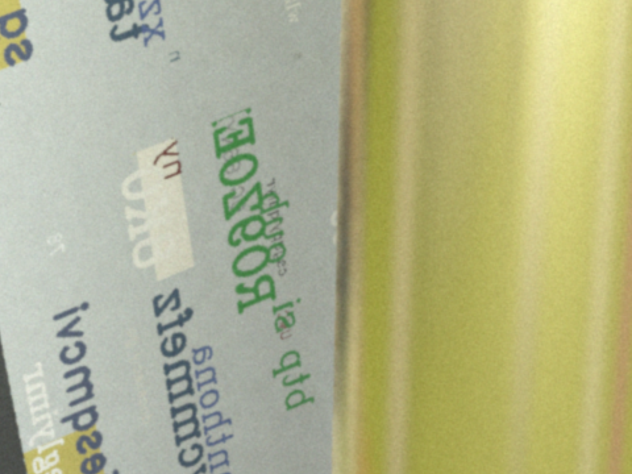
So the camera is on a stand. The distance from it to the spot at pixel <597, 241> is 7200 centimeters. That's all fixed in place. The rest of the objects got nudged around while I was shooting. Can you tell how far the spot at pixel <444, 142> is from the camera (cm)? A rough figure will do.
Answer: about 55 centimeters
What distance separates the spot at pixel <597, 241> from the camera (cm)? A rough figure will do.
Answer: Roughly 55 centimeters. The 7200 centimeters figure must have the wrong number or unit.
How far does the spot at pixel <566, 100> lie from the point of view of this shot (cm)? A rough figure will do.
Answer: about 54 centimeters
